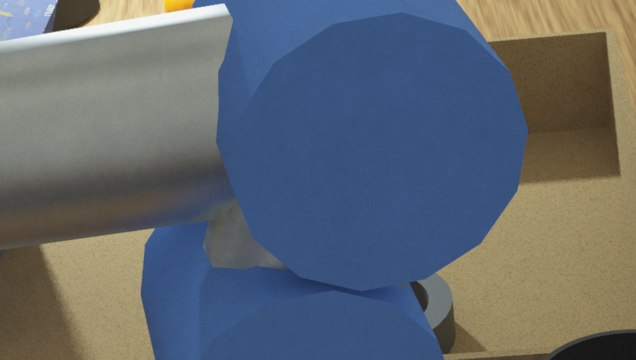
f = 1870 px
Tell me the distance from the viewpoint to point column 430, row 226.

0.677 m

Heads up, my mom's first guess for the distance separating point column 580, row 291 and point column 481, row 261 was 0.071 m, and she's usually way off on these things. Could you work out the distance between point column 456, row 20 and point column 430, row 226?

0.077 m

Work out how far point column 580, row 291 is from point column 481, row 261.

0.073 m

